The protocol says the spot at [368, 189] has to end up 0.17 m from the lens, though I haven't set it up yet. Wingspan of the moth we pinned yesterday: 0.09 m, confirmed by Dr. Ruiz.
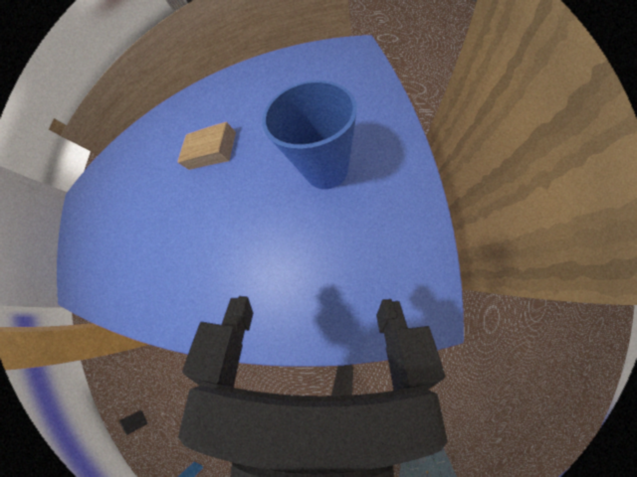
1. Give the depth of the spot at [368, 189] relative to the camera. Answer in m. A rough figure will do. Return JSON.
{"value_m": 0.22}
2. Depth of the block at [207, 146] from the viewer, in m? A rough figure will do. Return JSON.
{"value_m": 0.23}
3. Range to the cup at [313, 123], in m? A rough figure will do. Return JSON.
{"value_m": 0.18}
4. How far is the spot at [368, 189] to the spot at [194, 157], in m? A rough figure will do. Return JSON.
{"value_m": 0.23}
